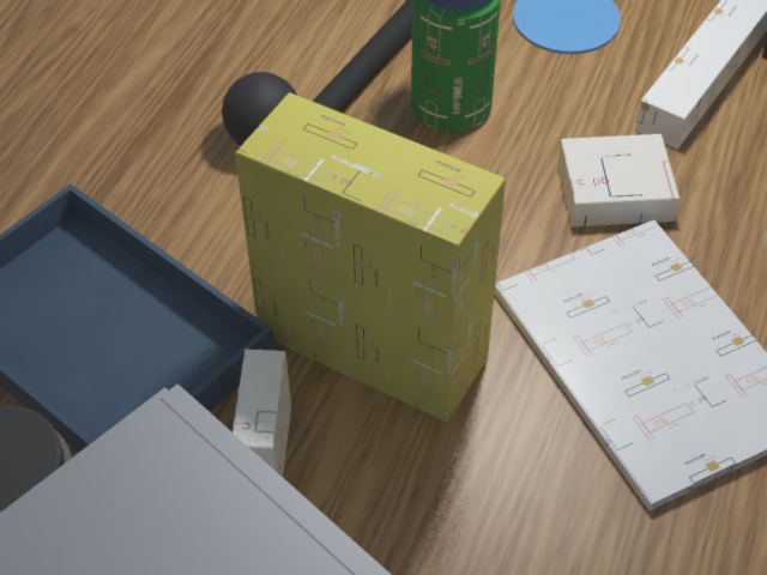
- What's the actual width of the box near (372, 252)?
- 187 mm
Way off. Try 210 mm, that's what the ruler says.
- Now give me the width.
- 210 mm
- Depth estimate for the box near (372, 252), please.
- 941 mm
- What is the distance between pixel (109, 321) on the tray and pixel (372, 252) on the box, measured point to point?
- 291 mm
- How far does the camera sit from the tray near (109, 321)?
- 1116 mm
